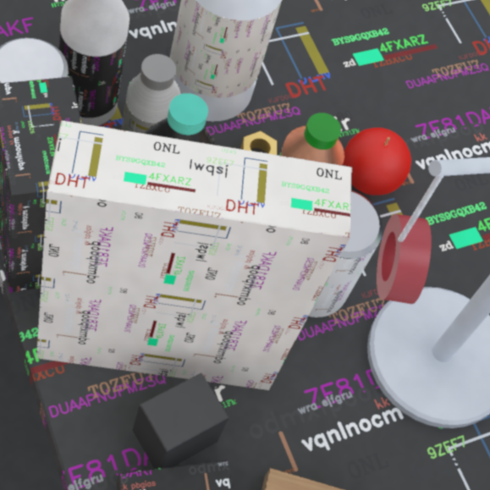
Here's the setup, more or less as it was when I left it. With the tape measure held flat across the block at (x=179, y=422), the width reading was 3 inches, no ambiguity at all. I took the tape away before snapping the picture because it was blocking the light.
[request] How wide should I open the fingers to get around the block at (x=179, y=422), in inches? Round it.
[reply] 3 inches
